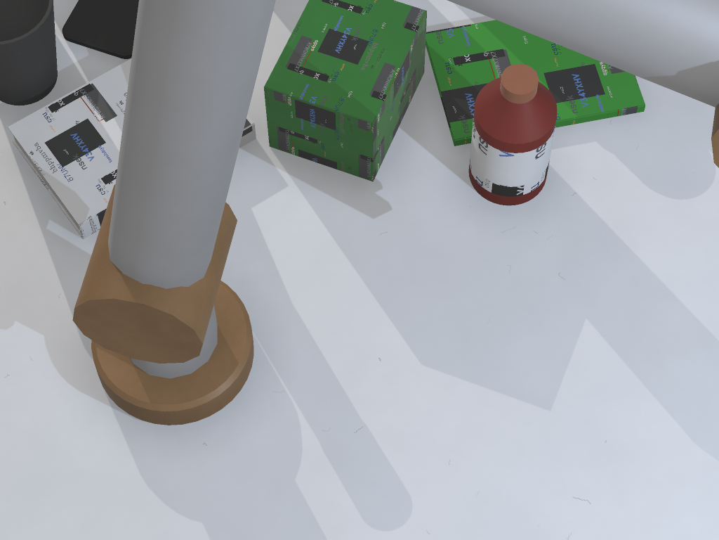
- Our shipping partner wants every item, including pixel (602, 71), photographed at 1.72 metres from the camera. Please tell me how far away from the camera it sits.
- 1.55 metres
